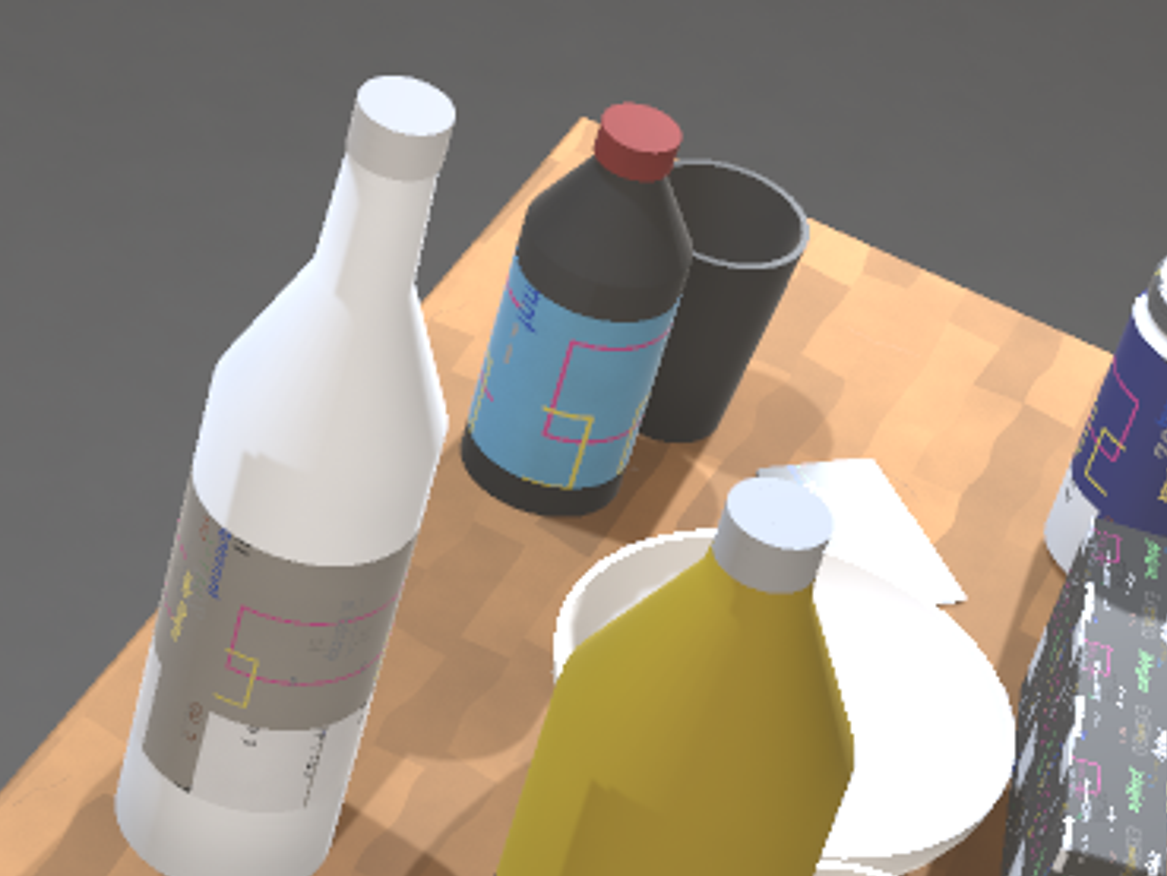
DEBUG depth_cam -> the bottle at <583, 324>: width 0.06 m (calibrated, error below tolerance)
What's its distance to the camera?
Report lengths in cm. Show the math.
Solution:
Actual span = 6.0 cm (your figure)
Edge pixels: (507, 284), (667, 334)
Apparent span = √((667 − 507)² + (334 − 284)²) = 168 px
Focal length ≈ 4320 px
Depth = focal length × actual span / apparent span = 4320 × 6.0 / 168 = 154.3 cm
